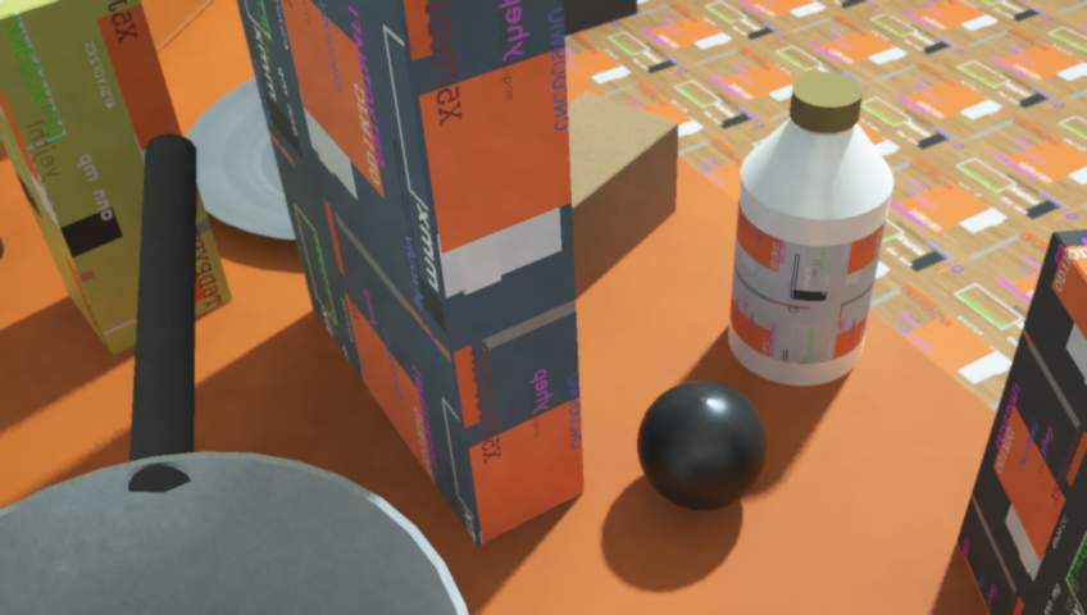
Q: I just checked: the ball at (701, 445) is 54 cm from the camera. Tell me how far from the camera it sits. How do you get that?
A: Depth ~ 54.0 cm (your figure)
Answer: 54.0 cm
